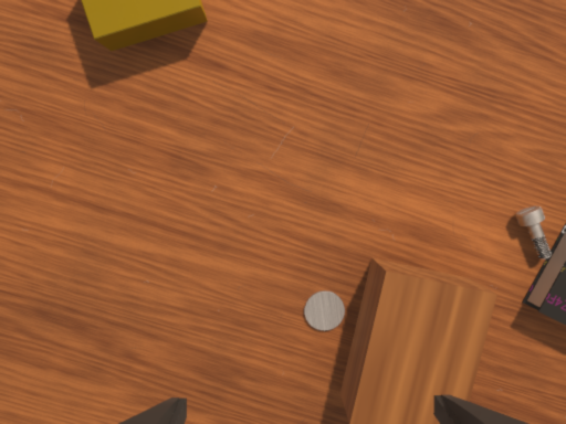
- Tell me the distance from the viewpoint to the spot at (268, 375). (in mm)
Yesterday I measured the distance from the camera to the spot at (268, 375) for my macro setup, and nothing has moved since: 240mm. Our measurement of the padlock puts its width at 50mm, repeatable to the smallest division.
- 240mm from the camera.
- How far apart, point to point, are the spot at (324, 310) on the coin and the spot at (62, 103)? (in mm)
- 150mm
